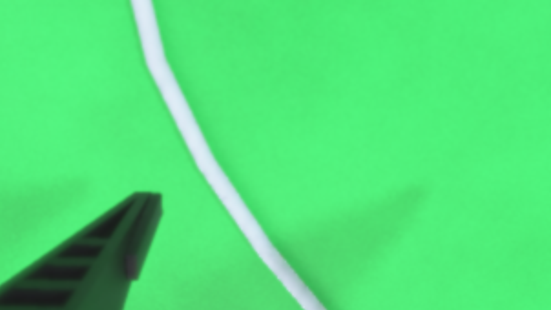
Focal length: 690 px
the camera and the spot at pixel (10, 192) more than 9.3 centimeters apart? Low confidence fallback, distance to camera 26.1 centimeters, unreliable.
yes

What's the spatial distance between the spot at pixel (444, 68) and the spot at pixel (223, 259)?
6.3 centimeters

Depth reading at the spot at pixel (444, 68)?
13.3 centimeters

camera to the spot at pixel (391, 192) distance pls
14.6 centimeters

